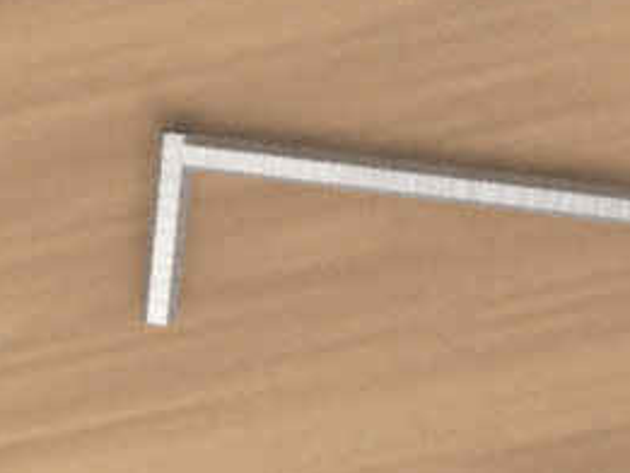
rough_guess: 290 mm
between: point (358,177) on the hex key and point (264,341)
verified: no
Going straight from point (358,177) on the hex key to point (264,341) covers 28 mm.
